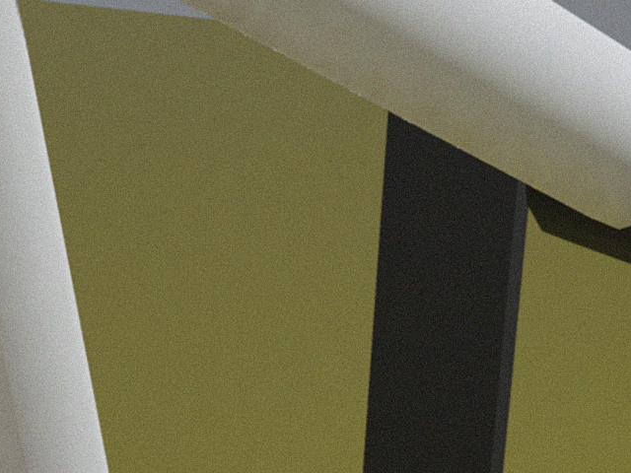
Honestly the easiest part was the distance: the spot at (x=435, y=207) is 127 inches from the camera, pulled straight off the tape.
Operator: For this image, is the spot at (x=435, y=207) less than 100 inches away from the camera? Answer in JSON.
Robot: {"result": false}
